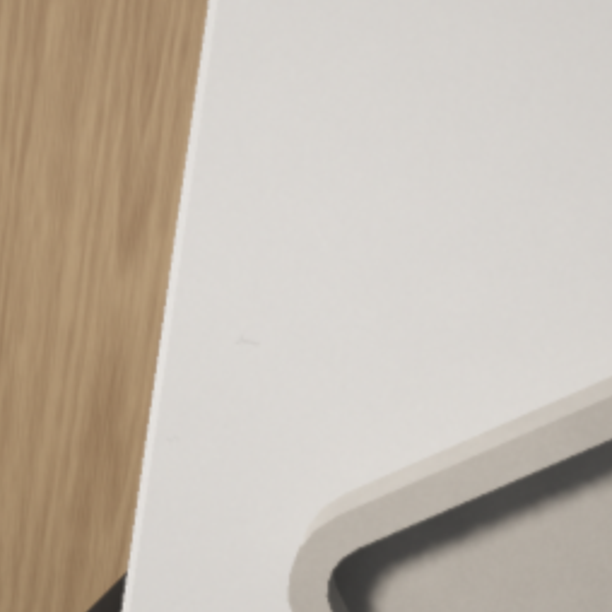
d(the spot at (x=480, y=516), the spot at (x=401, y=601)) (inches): 0.9
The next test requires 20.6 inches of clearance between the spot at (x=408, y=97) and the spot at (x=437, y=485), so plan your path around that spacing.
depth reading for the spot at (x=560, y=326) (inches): 4.9
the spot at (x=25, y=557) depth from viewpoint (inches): 35.4
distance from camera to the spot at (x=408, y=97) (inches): 5.1
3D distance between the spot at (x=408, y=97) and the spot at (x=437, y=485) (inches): 2.6
